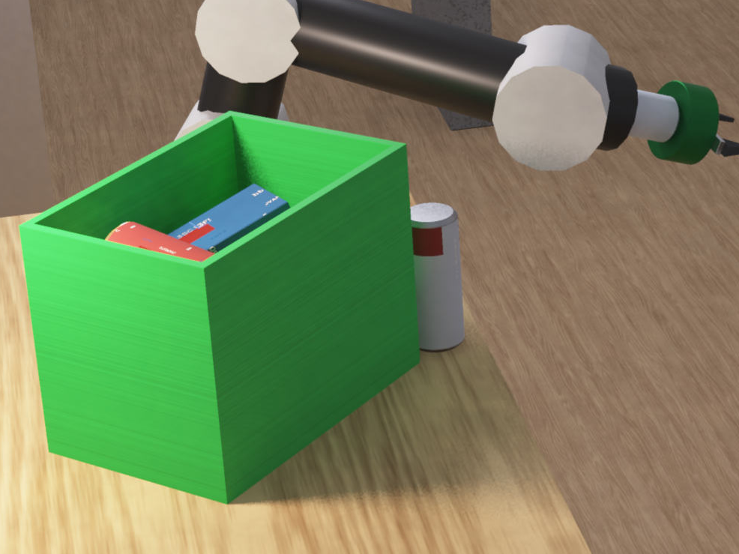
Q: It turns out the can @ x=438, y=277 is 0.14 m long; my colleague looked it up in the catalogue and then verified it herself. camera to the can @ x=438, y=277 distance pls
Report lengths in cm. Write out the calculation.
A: True size = 14.0 cm (as stated)
Edge pixels: (433, 203), (442, 351)
Size in the image = √((442 − 433)² + (351 − 203)²) = 148 px
Focal length ≈ 2500 px
Distance = focal length × true size / size in the image = 2500 × 14.0 / 148 = 236.5 cm
